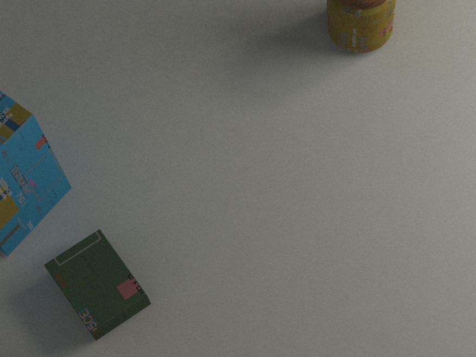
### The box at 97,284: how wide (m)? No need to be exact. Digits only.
0.06

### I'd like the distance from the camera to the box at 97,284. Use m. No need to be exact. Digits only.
1.05

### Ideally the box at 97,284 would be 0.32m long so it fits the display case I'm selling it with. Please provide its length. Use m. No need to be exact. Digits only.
0.09

